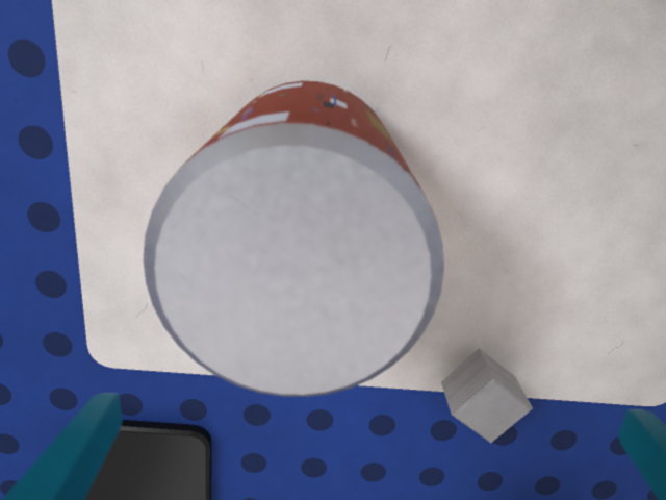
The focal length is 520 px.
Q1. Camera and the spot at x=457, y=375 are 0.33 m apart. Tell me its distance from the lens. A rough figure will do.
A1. 0.33 m

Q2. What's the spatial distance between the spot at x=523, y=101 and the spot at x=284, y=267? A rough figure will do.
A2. 0.18 m

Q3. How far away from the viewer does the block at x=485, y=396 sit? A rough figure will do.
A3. 0.3 m

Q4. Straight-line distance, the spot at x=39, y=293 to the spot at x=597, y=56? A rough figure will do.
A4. 0.34 m

